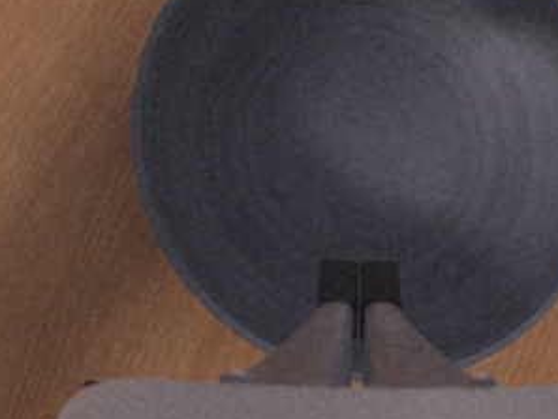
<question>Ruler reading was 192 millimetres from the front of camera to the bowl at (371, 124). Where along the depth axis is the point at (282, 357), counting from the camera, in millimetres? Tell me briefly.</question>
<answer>It's 88 millimetres away.</answer>
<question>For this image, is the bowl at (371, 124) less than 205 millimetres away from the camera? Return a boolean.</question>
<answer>true</answer>
